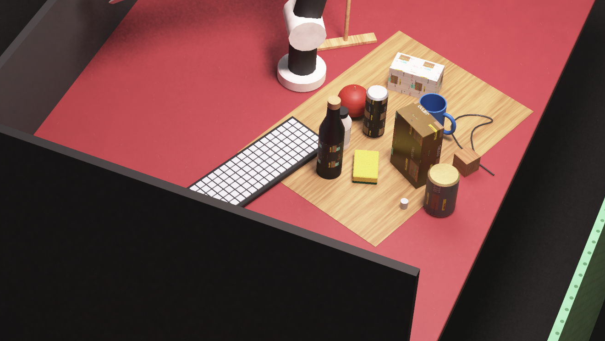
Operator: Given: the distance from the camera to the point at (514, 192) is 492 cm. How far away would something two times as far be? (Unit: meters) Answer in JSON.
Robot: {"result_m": 9.84}
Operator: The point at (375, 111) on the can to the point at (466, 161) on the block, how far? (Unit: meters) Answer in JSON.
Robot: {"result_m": 0.25}
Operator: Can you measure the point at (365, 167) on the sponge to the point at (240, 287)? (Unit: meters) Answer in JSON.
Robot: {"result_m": 0.78}
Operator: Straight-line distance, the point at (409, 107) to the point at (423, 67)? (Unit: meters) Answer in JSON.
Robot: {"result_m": 0.27}
